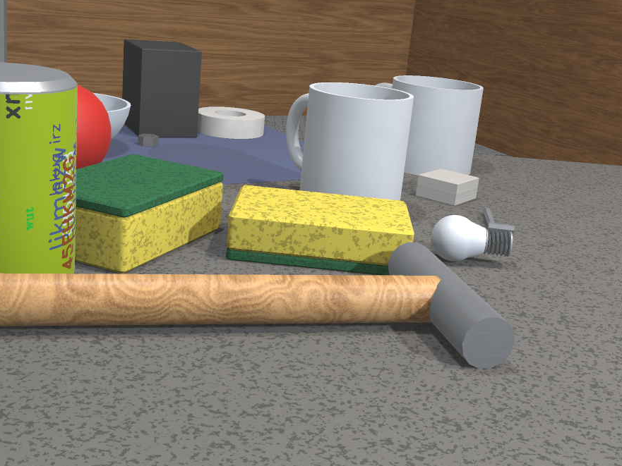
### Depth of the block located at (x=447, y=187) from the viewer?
About 27.8 in

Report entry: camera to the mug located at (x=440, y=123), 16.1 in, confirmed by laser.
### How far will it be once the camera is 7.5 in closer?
8.6 in

